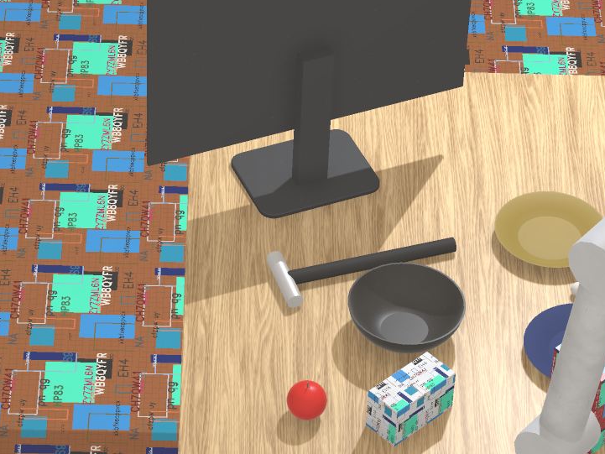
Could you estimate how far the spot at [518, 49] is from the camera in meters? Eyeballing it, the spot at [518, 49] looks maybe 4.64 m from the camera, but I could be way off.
6.33

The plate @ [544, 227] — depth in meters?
4.81

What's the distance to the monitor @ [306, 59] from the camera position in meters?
4.68

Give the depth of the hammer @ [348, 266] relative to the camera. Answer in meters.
4.7

